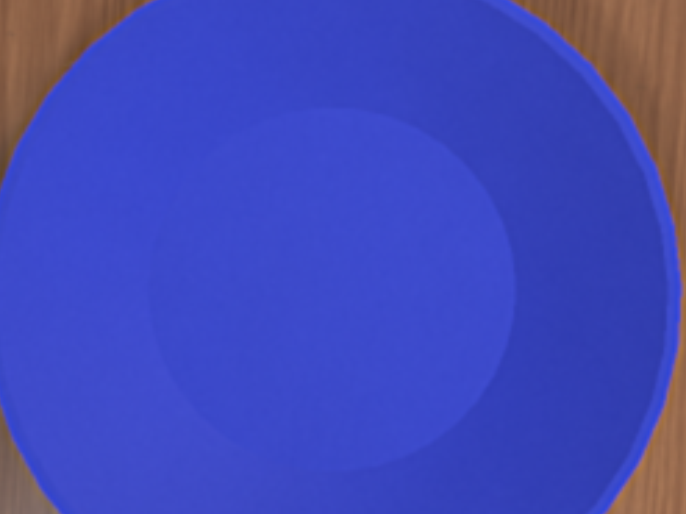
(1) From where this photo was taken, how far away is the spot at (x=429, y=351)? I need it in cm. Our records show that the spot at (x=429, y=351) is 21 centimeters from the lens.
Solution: 21 centimeters
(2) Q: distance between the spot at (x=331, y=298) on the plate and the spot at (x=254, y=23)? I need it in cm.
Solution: 5 centimeters
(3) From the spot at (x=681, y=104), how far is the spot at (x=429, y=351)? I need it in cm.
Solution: 6.2 centimeters
